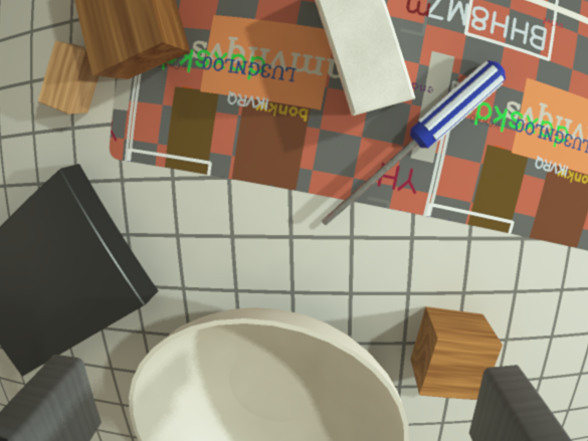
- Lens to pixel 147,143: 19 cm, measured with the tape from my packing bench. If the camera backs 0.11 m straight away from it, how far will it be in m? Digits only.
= 0.3
